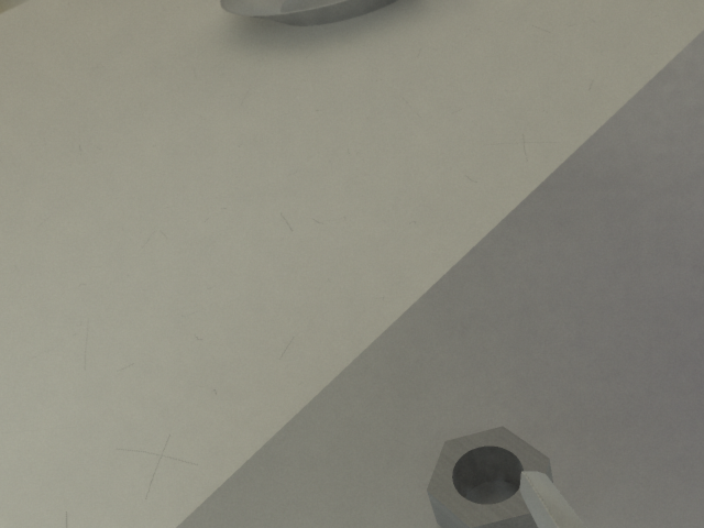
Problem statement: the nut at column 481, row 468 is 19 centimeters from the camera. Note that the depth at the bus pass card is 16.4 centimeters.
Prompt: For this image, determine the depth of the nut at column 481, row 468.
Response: Based on your figure, 19 centimeters.

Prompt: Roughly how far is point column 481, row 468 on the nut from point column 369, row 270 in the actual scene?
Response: Straight line: 10.6 centimeters.

